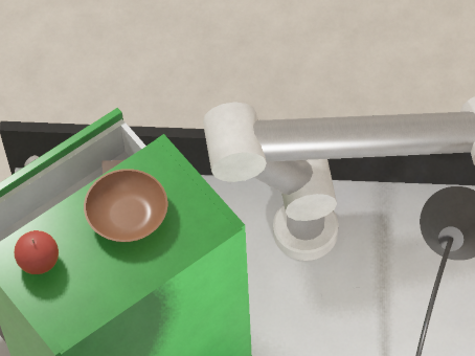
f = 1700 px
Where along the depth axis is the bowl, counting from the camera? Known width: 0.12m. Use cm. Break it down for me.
True span: about 12.0 cm, as given
Edges: (84, 205), (166, 205)
Span in pixels = 166 - 84 = 82 px
Distance from the camera = focal length * true span / span in pixels = 1700 * 12.0 / 82 = 248.8 cm
